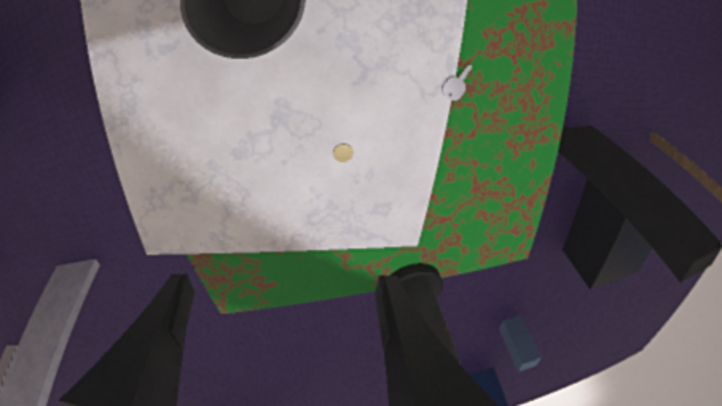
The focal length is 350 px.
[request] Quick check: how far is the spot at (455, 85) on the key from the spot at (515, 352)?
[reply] 216 centimeters
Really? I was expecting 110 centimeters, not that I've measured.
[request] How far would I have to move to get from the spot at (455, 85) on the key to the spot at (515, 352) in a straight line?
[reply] 216 centimeters
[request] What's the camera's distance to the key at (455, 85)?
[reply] 33.5 centimeters
